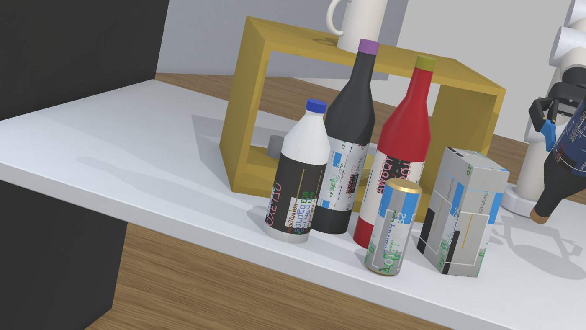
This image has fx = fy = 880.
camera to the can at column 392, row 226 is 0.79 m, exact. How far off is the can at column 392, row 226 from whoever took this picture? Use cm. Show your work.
Depth = 79.0 cm (as stated)
No estimate is needed, so the answer is 79.0 cm.
